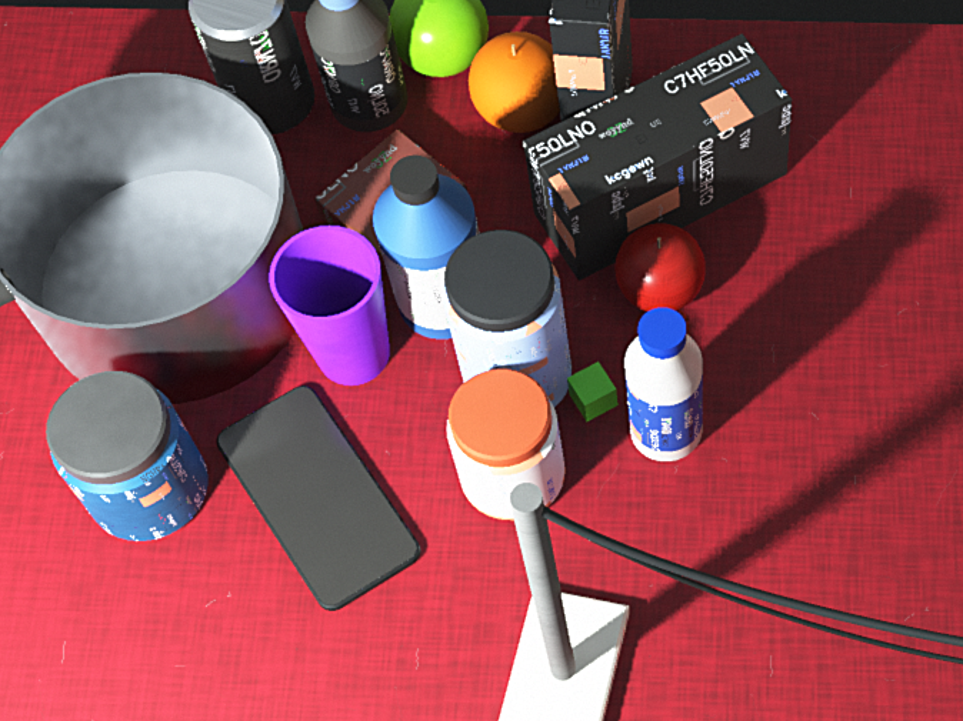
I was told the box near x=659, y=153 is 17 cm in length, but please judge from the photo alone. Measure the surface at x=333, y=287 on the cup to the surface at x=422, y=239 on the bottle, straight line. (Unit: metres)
About 0.1 meters, straight-line.
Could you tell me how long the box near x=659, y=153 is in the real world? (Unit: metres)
My estimate is 0.2 meters.
